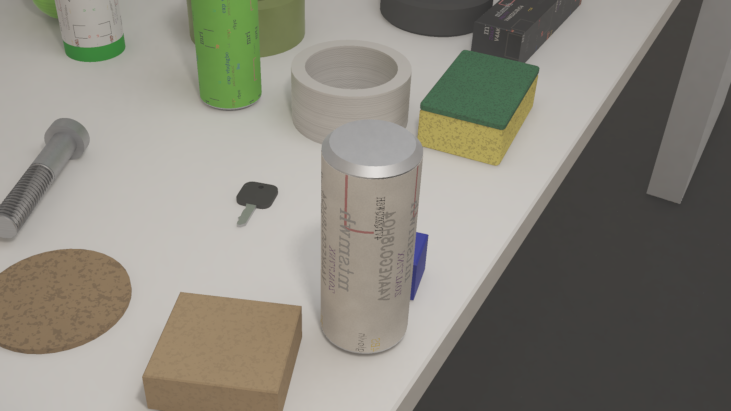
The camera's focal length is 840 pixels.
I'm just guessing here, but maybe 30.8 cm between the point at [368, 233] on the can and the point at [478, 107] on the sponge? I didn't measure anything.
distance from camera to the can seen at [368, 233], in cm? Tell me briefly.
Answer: Around 43.5 cm.
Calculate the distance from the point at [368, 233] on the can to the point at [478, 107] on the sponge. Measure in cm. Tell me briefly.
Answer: Looks like 25.1 cm.
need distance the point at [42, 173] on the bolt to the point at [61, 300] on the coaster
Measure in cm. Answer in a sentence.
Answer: It's about 11.9 cm.
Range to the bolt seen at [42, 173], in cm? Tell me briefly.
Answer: 59.2 cm.
